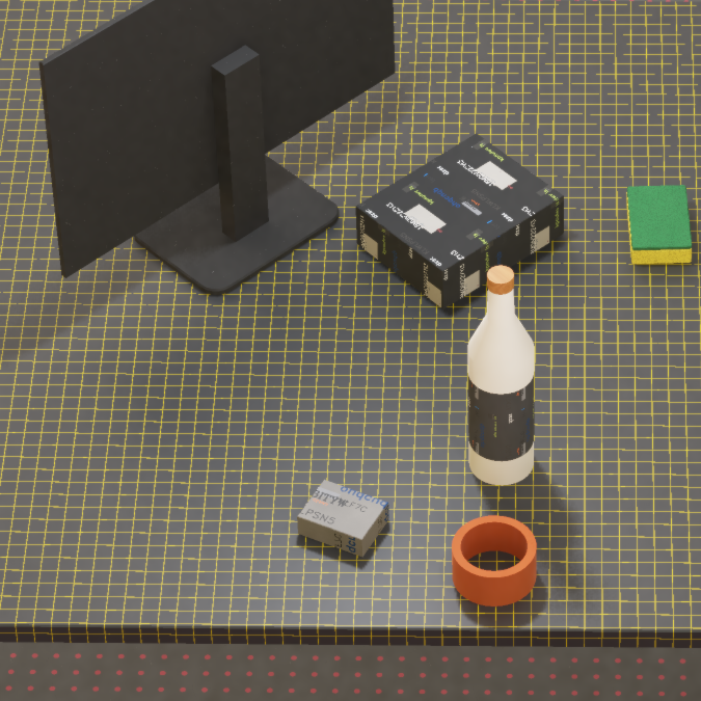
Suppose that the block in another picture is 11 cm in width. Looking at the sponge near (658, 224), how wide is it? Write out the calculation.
Depth ≈ 505.3 cm
Edge pixels: (628, 225), (688, 223)
Size in the image = √((688 - 628)² + (225 - 223)²) = 60 px
Focal length ≈ 4090 px
Physical size = depth · size in the image / focal length = 505.3 · 60 / 4090 = 7.4 cm
